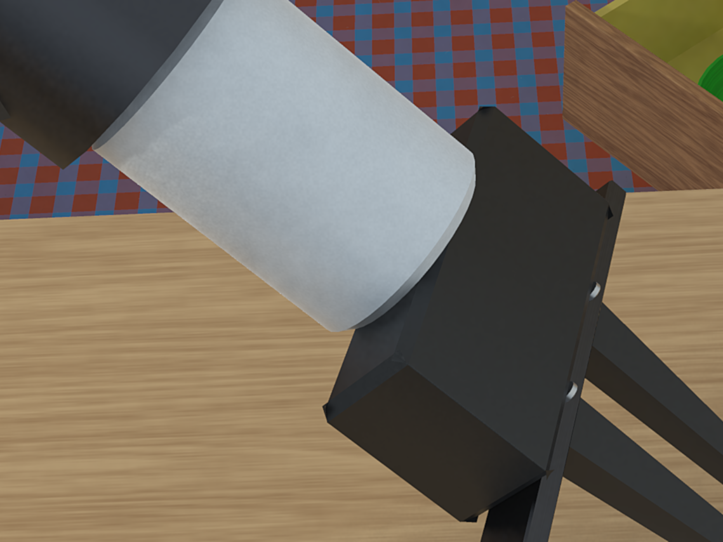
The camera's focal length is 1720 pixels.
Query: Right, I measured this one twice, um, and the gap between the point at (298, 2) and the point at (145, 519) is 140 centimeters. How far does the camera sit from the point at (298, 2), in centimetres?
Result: 193.8 centimeters.
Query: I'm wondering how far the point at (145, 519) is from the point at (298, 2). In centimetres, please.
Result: From what you told me, 140 centimeters.
